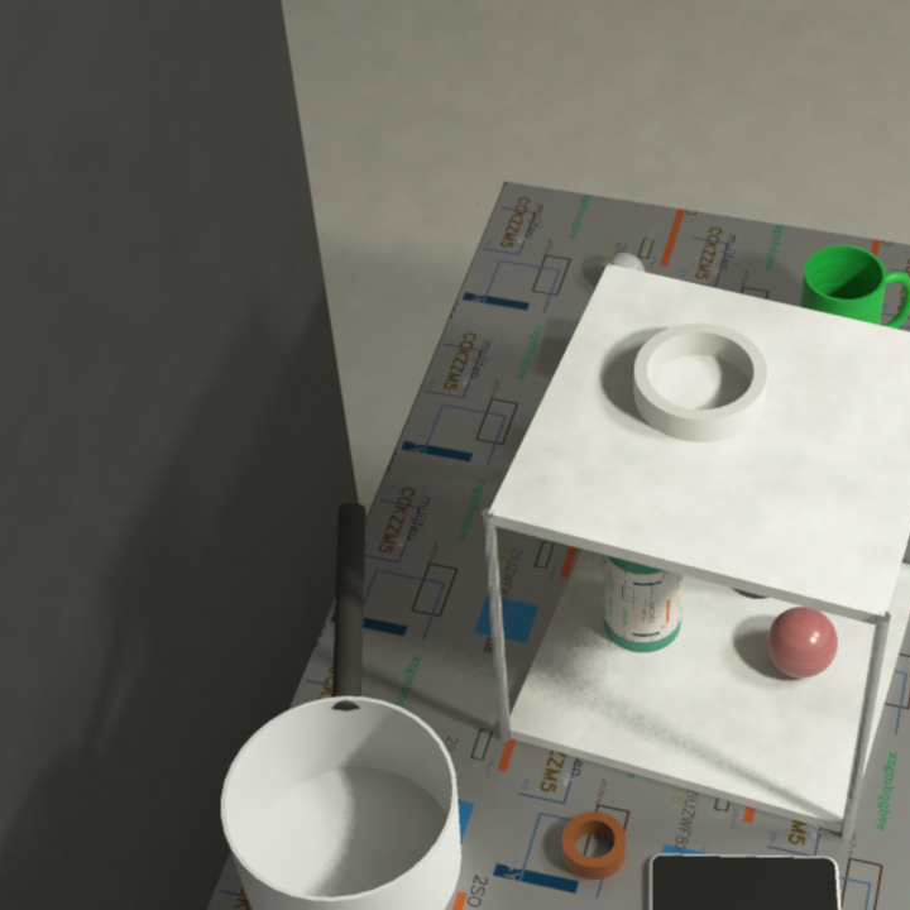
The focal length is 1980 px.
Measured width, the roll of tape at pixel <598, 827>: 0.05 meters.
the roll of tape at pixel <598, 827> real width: 0.05 meters
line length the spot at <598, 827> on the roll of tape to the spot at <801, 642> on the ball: 0.23 meters
